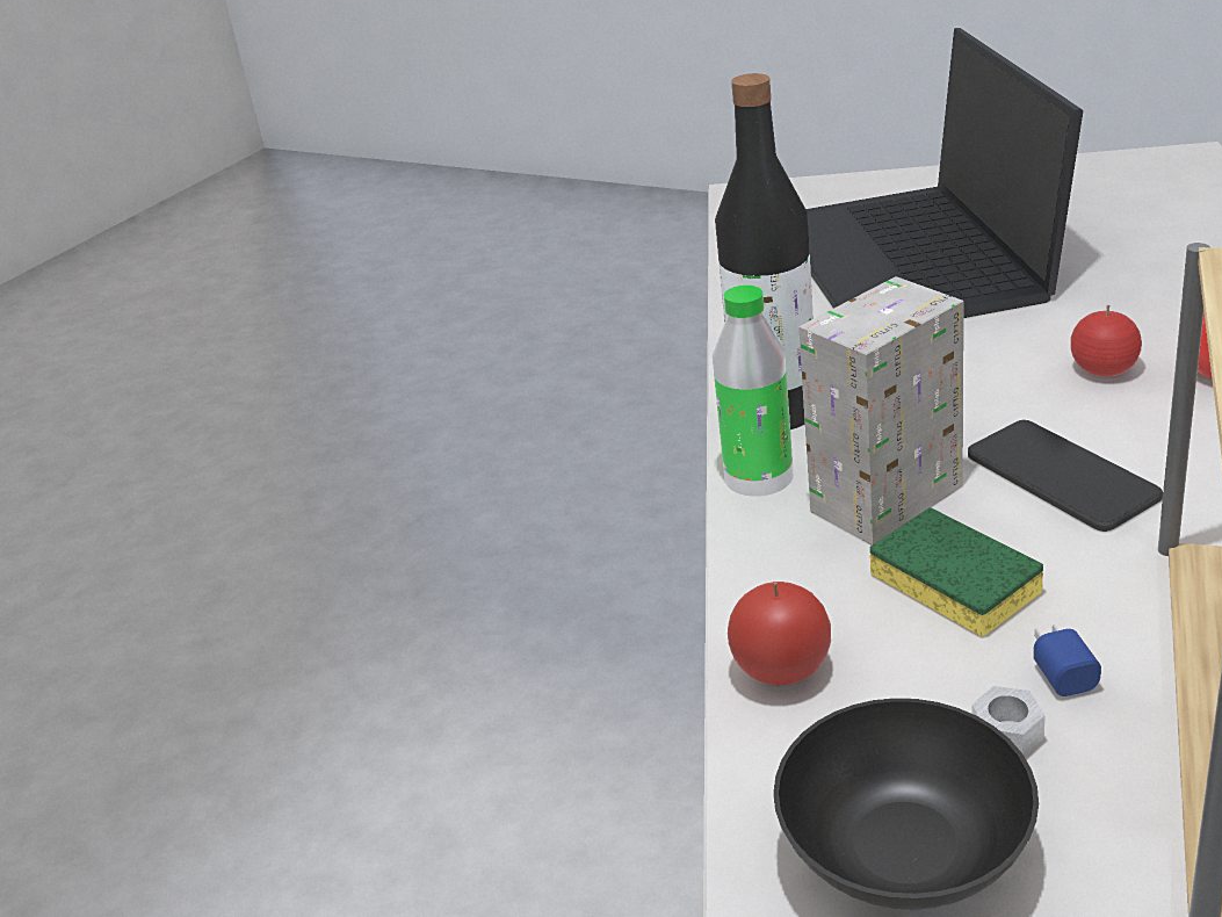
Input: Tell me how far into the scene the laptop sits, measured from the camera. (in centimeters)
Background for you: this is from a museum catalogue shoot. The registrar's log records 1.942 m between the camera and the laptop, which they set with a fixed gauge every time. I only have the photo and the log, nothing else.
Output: 194.2cm
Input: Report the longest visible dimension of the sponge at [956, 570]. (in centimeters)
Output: about 14.5cm
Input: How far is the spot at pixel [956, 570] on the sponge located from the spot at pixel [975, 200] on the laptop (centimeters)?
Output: about 83.6cm
